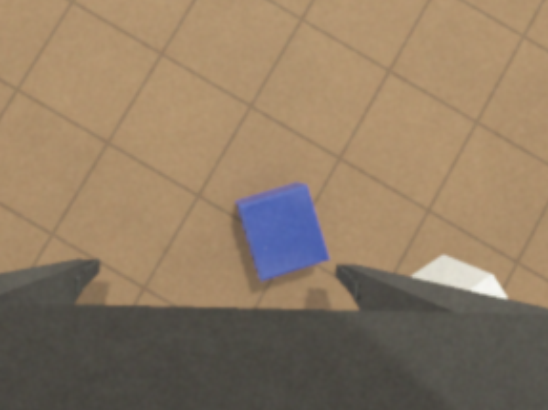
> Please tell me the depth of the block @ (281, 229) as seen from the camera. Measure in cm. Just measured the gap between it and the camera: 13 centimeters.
13 centimeters.
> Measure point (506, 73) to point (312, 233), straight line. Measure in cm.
11 centimeters.
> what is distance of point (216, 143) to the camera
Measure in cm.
14 centimeters.
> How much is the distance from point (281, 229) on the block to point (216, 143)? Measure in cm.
4 centimeters.
